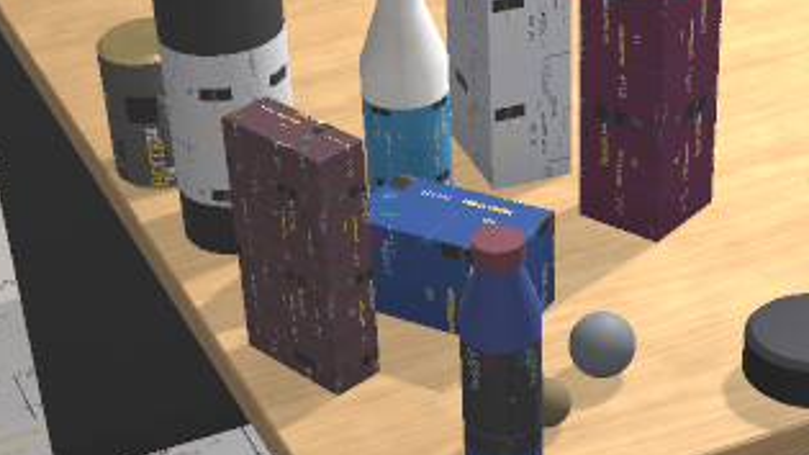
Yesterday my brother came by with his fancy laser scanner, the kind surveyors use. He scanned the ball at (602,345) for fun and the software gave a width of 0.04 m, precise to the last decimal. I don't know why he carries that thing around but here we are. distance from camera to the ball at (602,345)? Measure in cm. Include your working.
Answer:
True span = 4.0 cm, as given
Endpoints: (568, 344), (635, 344)
Span in pixels = 635 − 568 = 67 px
Focal length ≈ 1930 px
Depth = focal length × true span / span in pixels = 1930 × 4.0 / 67 = 115.2 cm
